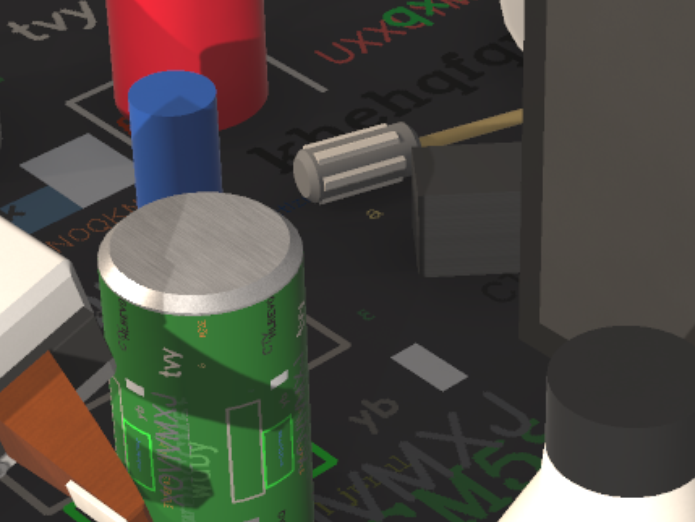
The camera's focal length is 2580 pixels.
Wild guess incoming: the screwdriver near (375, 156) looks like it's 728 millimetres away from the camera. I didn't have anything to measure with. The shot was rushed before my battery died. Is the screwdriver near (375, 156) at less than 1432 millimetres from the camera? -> yep
